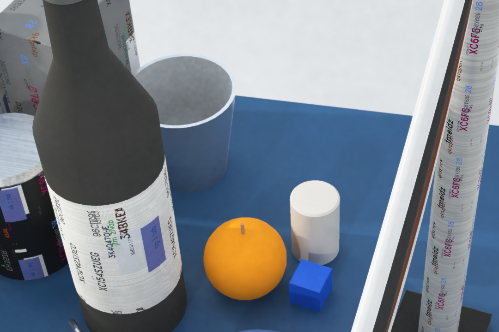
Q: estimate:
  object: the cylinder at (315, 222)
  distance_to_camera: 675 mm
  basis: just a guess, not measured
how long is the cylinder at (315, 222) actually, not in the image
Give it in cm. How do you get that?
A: Depth ≈ 78.3 cm
Edge pixels: (314, 180), (314, 262)
Span in the image = 262 − 180 = 82 px
Focal length ≈ 1060 px
Actual span = depth × span in the image ÷ focal length = 78.3 × 82 ÷ 1060 = 6.1 cm
